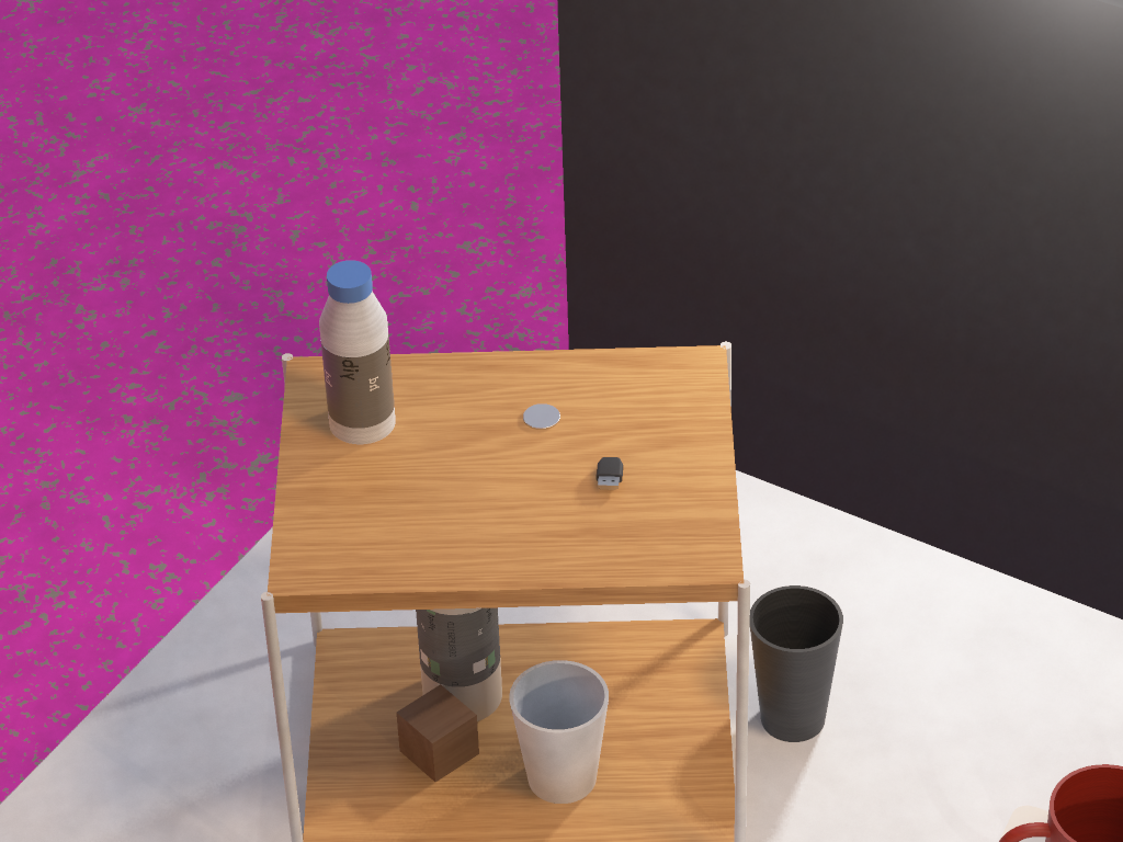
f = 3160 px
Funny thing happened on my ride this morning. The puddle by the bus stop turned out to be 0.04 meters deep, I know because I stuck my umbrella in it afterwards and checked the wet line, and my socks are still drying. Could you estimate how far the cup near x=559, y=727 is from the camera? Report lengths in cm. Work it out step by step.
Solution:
Physical size ≈ 6.4 cm
Edges: (519, 741), (604, 721)
Size in the image = √((604 − 519)² + (741 − 721)²) = 87 px
Distance from the camera = focal length × physical size ÷ size in the image = 3160 × 6.4 ÷ 87 = 232.5 cm
